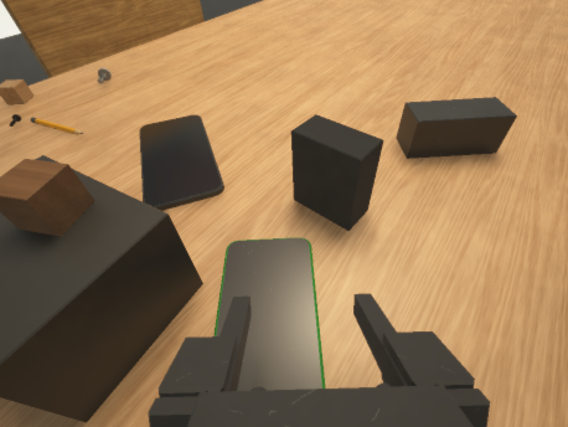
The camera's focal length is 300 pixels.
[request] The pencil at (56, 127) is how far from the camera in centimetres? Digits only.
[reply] 38.5
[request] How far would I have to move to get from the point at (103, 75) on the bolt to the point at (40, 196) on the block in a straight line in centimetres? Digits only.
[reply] 43
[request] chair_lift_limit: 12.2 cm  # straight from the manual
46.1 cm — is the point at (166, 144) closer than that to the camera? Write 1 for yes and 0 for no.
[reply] 1
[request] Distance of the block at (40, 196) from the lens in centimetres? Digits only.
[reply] 14.4
